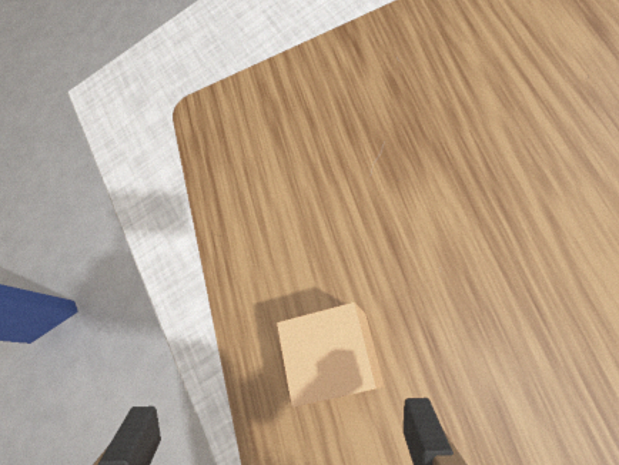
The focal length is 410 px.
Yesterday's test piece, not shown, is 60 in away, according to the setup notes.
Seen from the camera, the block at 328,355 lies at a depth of 7.4 in.
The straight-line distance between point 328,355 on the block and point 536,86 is 7.8 in.
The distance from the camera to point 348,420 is 8.4 in.
